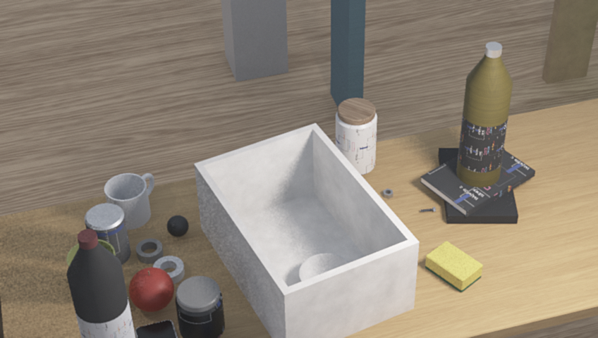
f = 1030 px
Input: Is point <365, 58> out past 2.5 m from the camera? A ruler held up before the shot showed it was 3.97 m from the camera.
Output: yes
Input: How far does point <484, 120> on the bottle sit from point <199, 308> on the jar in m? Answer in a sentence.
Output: I get 0.67 m.
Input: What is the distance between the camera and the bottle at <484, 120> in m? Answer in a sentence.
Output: The depth is 2.01 m.
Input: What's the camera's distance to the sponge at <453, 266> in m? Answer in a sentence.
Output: The depth is 1.96 m.
